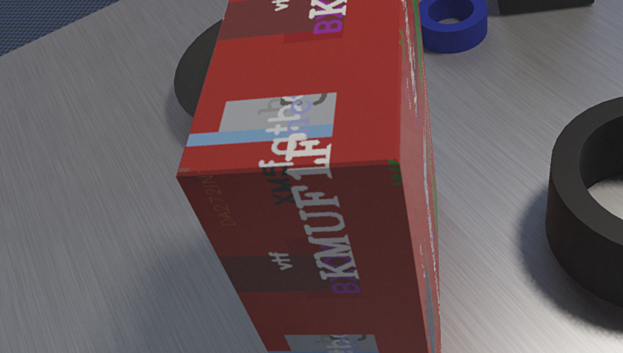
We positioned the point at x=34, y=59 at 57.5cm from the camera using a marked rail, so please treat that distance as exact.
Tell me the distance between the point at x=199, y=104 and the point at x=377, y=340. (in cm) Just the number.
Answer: 9.9
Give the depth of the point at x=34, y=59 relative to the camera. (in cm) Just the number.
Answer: 57.5
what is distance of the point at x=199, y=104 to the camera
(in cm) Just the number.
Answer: 18.6
